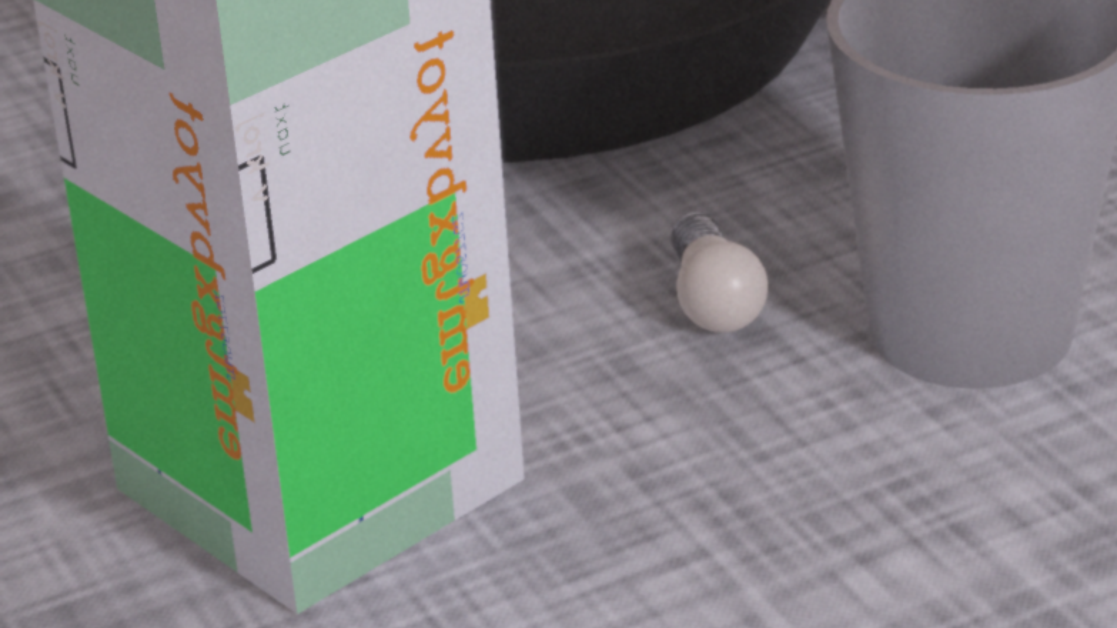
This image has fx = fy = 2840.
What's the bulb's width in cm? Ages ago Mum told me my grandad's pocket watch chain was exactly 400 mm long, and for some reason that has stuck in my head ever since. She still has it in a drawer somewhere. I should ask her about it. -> 2.2
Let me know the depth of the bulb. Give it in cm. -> 75.4
